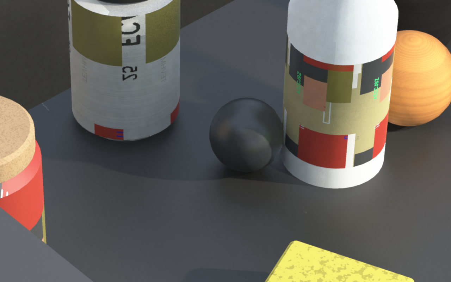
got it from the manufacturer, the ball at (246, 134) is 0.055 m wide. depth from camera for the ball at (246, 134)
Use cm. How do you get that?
Physical size = 5.5 cm (your figure)
Edge pixels: (215, 155), (277, 114)
Size in pixels = √((277 - 215)² + (155 - 114)²) = 74 px
Focal length ≈ 1820 px
Distance = focal length · physical size / size in pixels = 1820 · 5.5 / 74 = 135.3 cm
